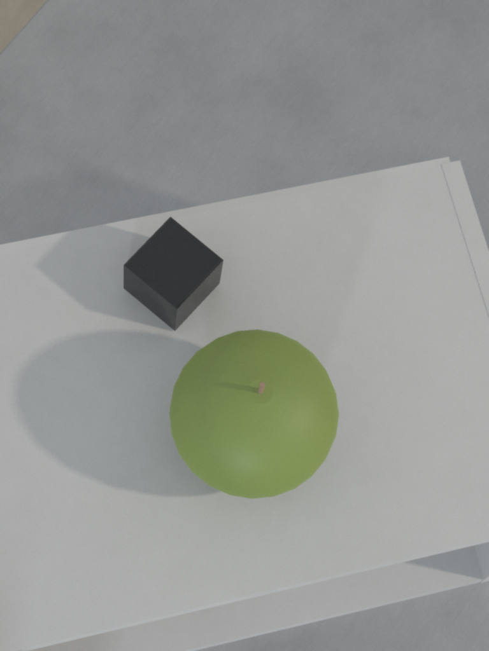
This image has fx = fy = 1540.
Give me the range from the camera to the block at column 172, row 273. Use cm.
75 centimeters
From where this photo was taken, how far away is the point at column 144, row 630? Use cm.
88 centimeters
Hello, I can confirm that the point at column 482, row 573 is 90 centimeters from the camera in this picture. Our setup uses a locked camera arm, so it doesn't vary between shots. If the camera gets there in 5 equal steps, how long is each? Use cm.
18 centimeters
